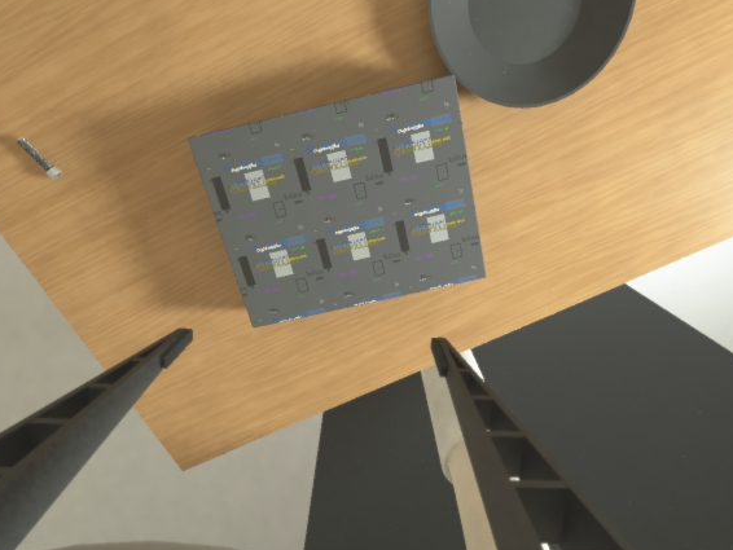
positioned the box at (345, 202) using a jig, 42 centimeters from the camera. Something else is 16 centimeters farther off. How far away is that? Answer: 58 centimeters.
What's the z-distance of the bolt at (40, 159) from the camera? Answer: 44.5 centimeters.
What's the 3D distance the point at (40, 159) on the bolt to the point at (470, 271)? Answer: 41.9 centimeters.
